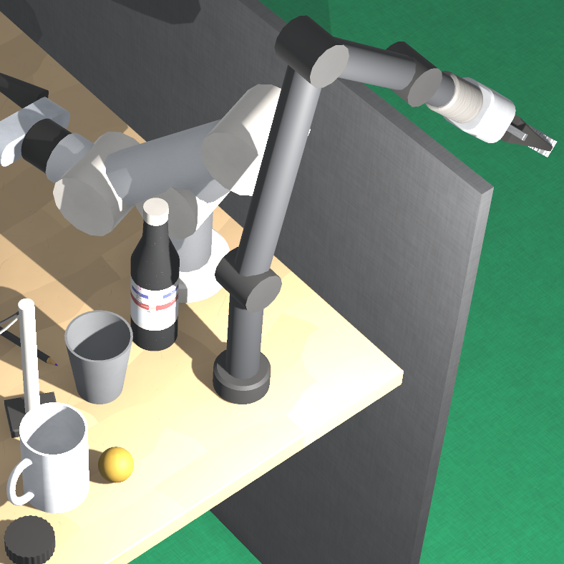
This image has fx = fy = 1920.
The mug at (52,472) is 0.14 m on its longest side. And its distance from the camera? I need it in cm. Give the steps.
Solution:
Physical size = 14.0 cm, as given
Opposite edges: (42, 510), (66, 404)
Apparent size = sqrt((66 - 42)**2 + (510 - 404)**2) = 109 px
Depth = focal length * physical size / apparent size = 1920 * 14.0 / 109 = 246.6 cm
